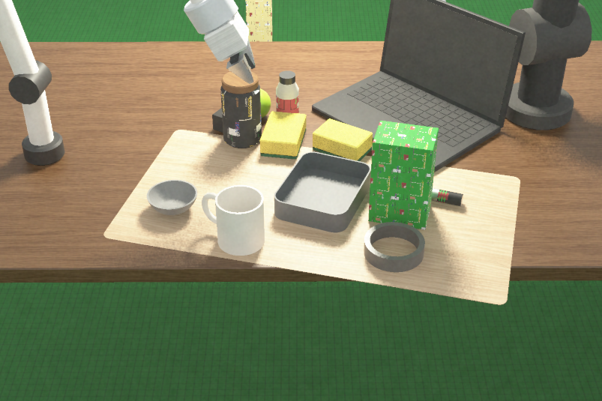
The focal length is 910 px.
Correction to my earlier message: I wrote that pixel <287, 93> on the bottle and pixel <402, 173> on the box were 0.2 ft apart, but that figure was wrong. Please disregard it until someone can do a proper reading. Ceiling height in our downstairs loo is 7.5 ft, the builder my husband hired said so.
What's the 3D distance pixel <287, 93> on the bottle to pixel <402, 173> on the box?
1.2 ft.
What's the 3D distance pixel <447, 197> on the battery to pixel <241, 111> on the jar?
1.3 ft.
